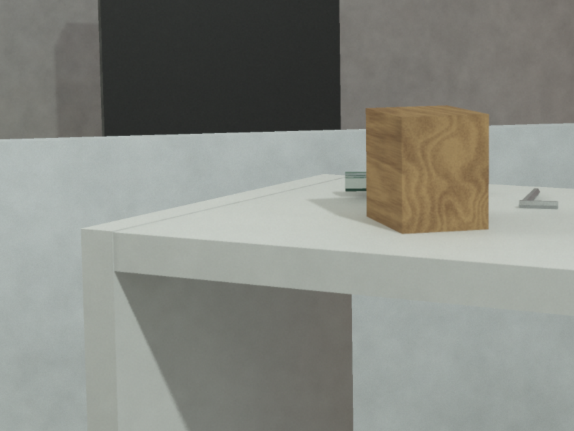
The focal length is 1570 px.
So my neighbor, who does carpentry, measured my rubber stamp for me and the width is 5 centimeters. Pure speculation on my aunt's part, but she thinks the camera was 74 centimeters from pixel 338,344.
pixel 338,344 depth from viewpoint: 86 centimeters
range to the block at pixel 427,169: 66 centimeters
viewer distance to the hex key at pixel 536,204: 73 centimeters
